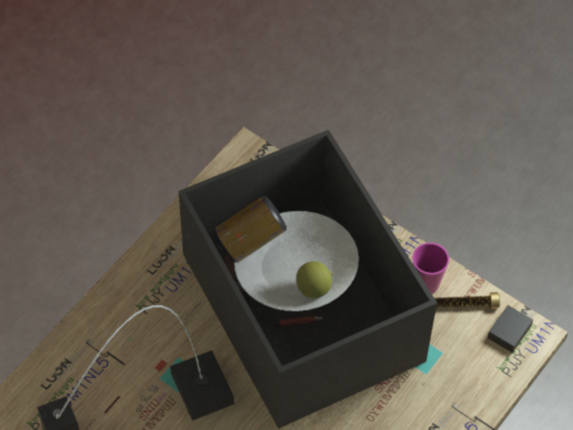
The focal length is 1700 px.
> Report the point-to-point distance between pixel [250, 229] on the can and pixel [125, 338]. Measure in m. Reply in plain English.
It comes to 0.34 m.
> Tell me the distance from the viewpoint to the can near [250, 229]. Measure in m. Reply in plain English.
Estimated at 2.97 m.
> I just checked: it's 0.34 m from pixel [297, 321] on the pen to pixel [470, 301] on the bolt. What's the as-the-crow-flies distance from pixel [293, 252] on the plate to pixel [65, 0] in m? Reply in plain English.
Straight line: 1.6 m.
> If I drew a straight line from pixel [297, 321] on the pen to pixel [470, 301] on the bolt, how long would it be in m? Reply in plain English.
0.34 m, as you mentioned.
